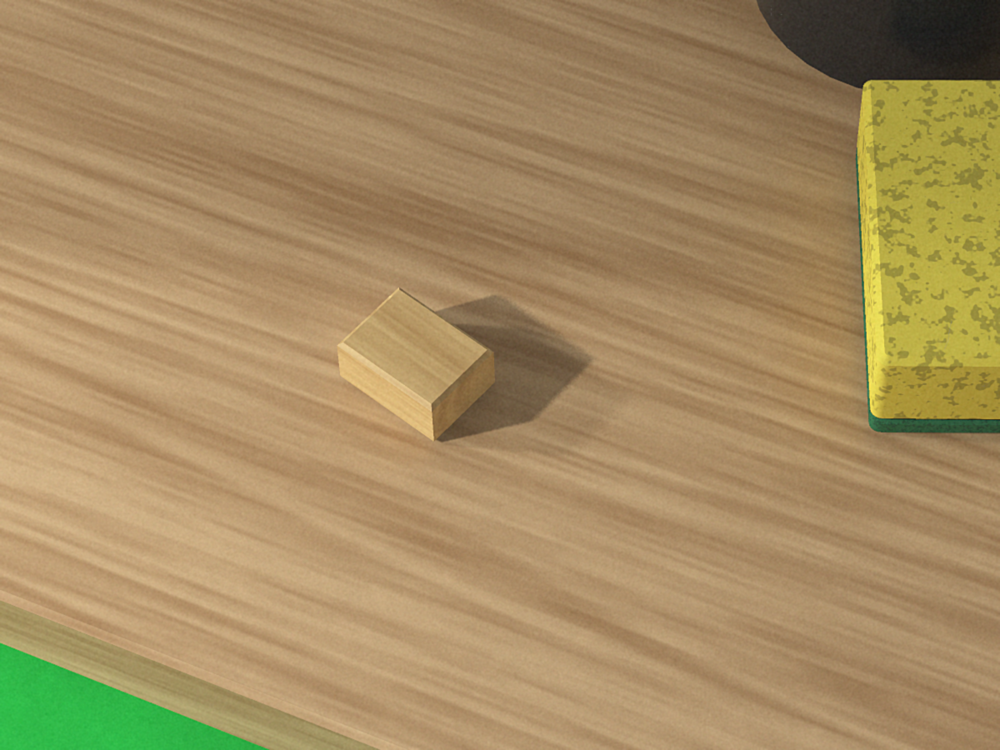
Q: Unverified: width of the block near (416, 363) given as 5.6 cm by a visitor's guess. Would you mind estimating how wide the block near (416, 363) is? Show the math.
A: Depth: about 93.3 cm
Edge pixels: (360, 323), (472, 403)
Span in the image = sqrt((472 - 360)^2 + (403 - 323)^2) = 138 px
Focal length: about 3310 px
Physical span = depth * span in the image / focal length = 93.3 * 138 / 3310 = 3.9 cm
